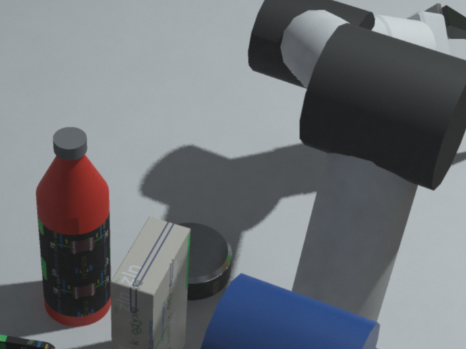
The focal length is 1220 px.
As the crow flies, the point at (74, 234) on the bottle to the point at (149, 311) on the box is 12.2 cm.
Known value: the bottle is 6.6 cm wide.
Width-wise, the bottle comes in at 6.6 cm.
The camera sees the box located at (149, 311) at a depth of 104.8 cm.
